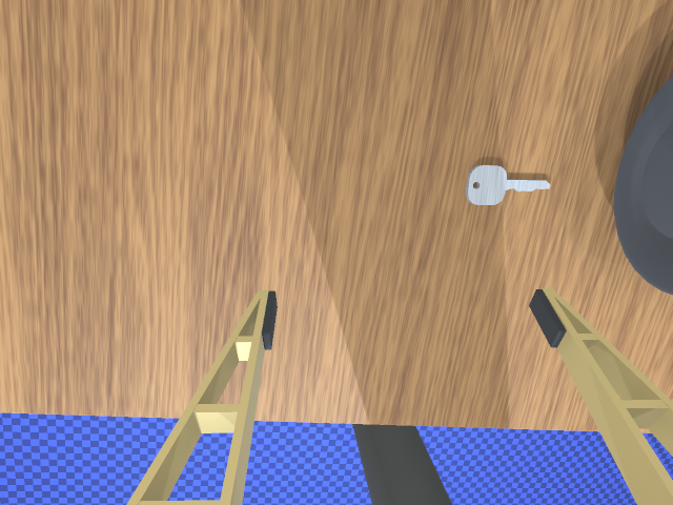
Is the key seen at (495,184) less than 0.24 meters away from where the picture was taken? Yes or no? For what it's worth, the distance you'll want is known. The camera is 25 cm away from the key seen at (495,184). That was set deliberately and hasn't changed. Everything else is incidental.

No.

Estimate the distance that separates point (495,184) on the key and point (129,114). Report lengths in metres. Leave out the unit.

0.217

